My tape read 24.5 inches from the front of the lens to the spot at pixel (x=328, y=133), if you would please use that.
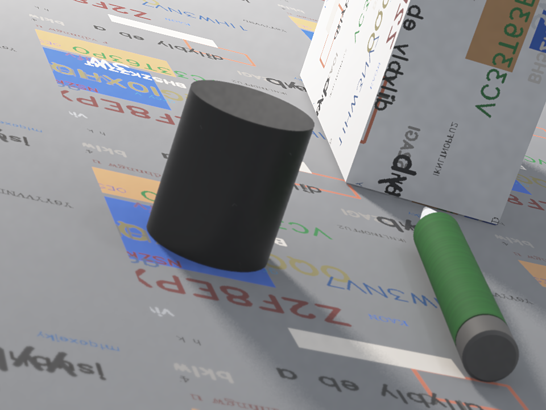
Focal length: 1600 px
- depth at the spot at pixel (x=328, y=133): 24.5 inches
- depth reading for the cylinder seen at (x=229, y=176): 17.5 inches
